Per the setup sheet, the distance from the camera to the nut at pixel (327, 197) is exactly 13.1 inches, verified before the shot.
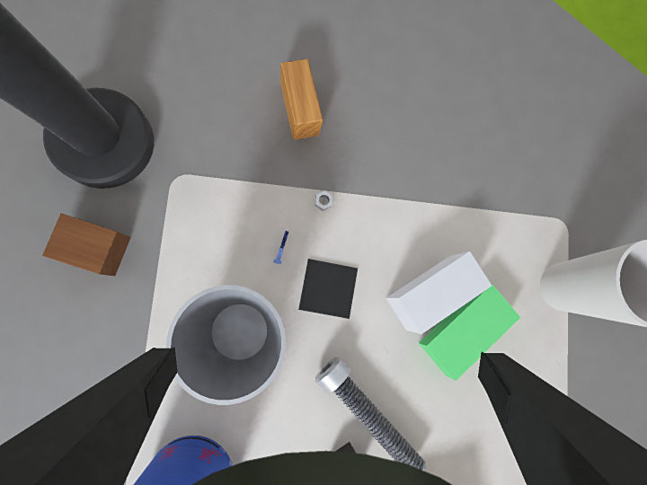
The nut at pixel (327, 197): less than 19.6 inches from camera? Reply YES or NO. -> YES
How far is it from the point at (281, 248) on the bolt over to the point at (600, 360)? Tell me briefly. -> Straight line: 11.1 inches.
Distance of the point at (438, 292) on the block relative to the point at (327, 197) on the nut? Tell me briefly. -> I get 4.5 inches.
